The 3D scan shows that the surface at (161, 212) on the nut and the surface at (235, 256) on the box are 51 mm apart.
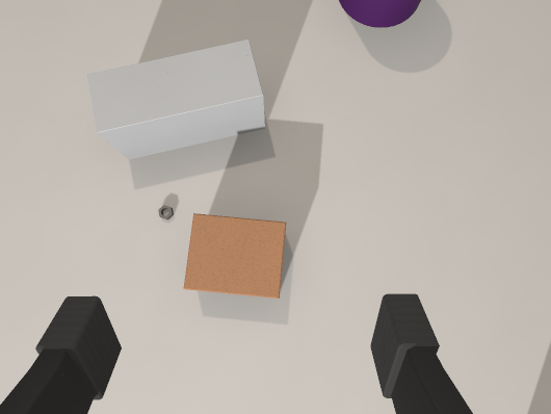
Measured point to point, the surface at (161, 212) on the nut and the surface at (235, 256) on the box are 51 mm apart.
